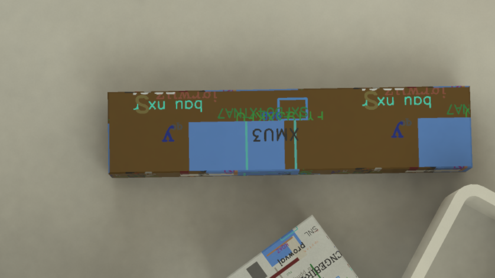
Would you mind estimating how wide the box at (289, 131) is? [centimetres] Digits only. 4.8
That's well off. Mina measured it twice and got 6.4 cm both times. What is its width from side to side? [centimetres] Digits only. 6.4
